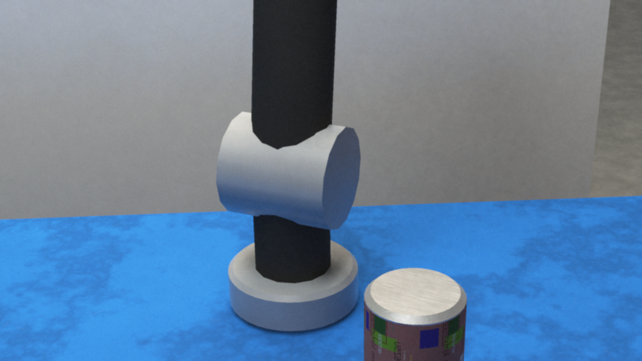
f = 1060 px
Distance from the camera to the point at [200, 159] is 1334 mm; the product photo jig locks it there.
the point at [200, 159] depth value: 1334 mm
